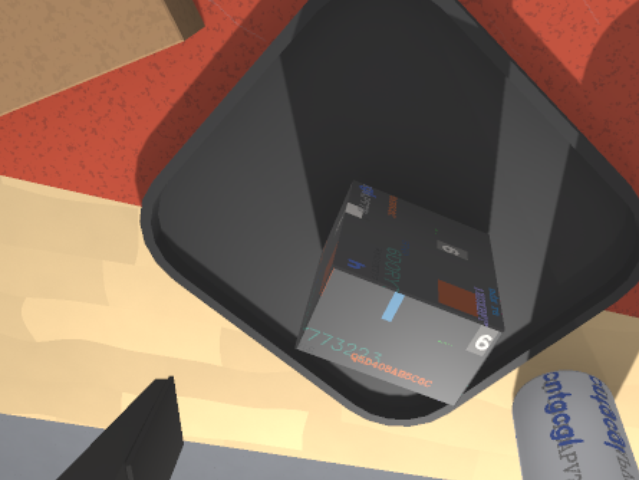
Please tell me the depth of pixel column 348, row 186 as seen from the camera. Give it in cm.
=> 28.3
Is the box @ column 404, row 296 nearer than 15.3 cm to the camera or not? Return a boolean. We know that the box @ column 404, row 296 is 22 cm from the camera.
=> false
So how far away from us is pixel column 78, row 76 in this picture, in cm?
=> 24.8
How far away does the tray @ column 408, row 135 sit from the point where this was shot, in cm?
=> 26.4
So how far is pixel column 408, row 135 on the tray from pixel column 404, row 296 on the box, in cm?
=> 7.8
